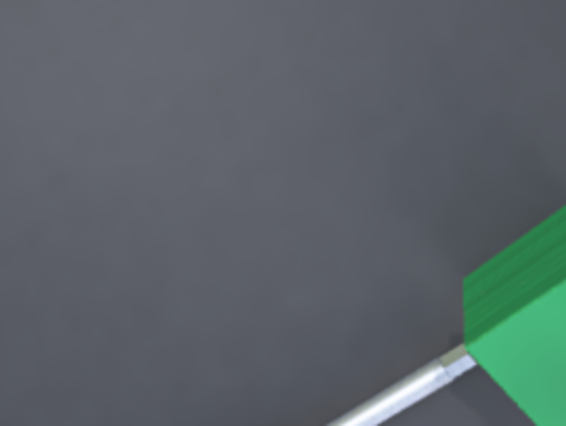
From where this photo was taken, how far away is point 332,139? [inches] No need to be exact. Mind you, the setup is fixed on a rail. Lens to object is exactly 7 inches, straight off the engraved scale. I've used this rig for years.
7 inches
